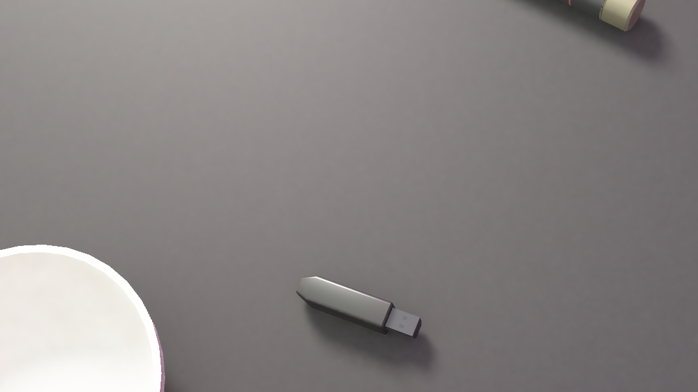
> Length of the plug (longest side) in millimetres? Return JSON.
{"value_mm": 52}
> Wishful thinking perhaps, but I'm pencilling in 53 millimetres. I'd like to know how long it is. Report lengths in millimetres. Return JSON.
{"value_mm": 52}
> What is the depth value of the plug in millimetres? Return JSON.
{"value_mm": 388}
